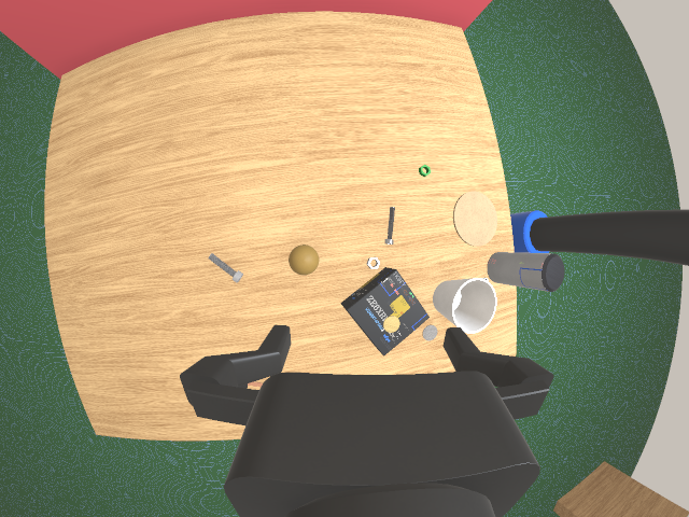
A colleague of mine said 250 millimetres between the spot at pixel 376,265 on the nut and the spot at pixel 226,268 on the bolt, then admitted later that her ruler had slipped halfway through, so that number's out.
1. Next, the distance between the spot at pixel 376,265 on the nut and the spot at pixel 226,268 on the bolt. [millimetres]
207
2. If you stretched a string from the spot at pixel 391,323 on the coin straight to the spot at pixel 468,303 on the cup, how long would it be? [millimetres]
142
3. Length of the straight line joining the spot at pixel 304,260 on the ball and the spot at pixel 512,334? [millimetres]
407
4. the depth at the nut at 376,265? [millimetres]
408
